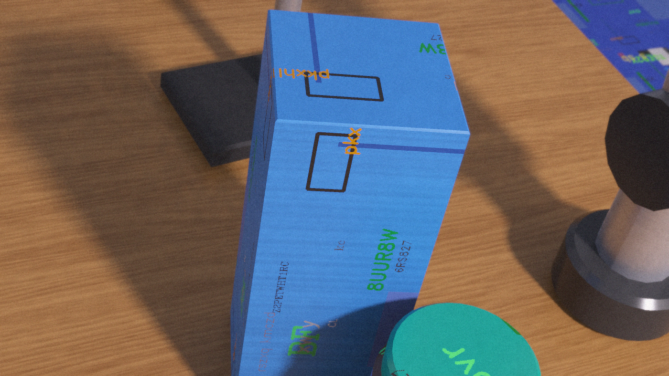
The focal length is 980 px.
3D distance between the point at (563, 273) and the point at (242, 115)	22.1 centimetres.
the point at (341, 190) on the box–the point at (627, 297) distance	22.9 centimetres.
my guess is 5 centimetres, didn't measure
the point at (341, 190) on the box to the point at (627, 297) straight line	22.9 centimetres.
